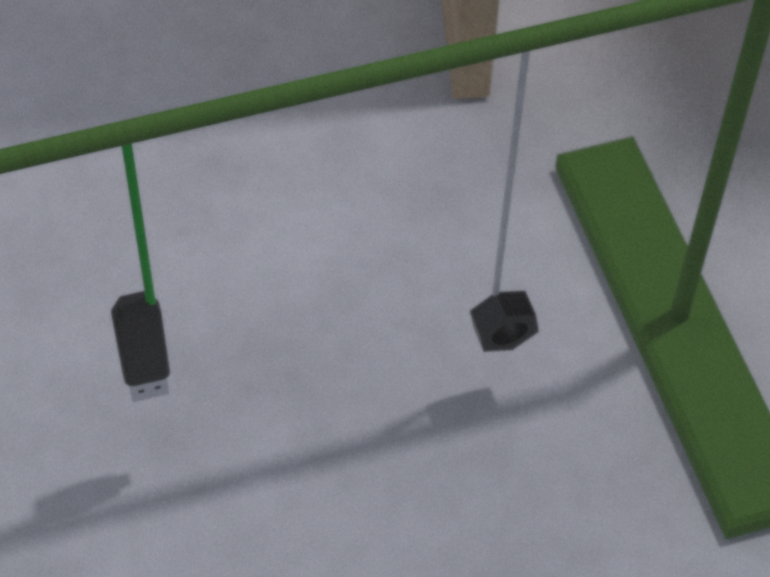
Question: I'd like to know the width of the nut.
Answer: It's about 2 cm across.

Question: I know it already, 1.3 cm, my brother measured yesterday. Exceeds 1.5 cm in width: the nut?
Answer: no

